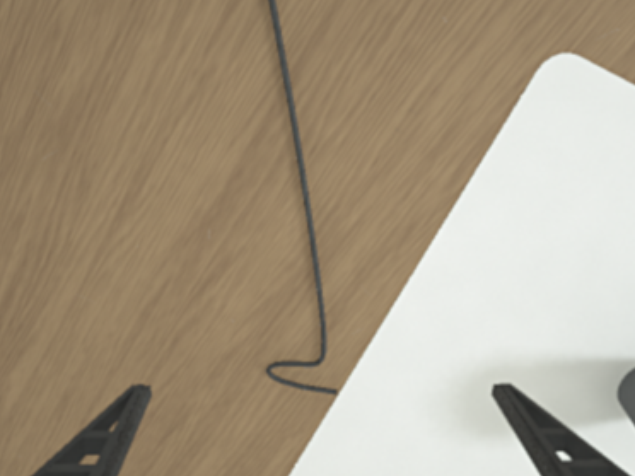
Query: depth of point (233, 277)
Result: About 0.31 m.
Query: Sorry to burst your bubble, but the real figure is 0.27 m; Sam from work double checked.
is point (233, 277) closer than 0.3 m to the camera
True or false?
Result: True.
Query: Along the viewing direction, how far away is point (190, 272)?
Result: About 0.27 m.
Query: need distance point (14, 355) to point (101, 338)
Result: About 0.06 m.
